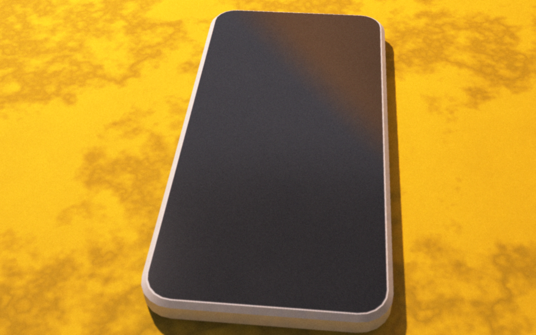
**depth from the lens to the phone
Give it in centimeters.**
22 cm

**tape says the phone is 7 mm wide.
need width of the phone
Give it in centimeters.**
Roughly 7 cm. The 7 mm figure must have the wrong number or unit.

